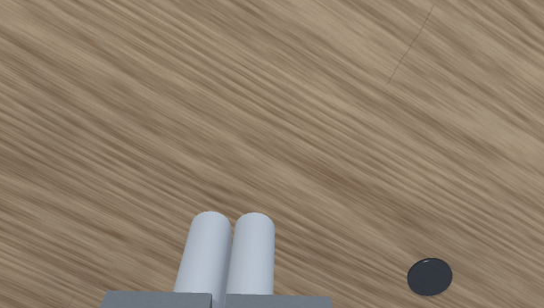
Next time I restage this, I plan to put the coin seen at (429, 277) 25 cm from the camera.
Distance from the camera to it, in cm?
24.4

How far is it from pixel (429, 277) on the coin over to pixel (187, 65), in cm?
13.8

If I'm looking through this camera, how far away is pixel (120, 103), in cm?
21.3

